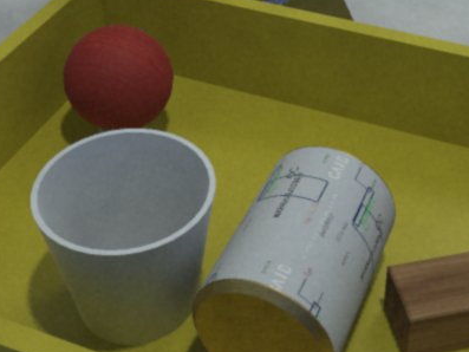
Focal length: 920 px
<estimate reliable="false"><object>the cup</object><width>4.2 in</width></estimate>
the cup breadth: 3.3 in
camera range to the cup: 20.3 in
